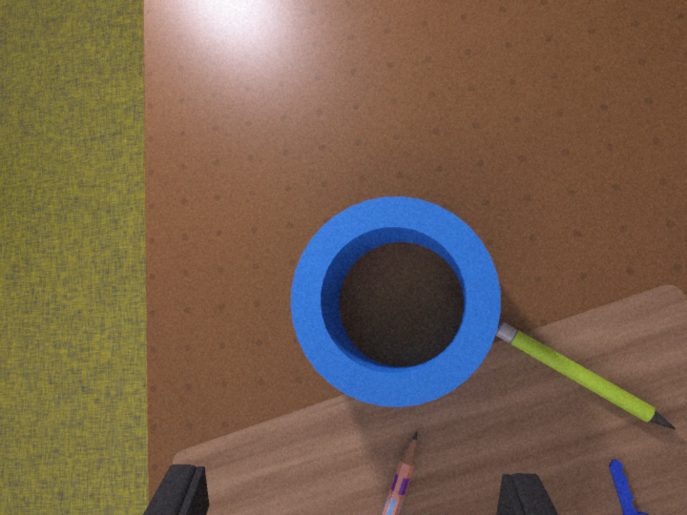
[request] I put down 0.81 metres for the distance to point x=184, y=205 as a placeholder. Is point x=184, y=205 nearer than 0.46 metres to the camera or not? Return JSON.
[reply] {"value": true}
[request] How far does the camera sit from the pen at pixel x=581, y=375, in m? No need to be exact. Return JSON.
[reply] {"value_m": 0.28}
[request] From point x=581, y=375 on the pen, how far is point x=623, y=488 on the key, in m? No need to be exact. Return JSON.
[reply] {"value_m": 0.06}
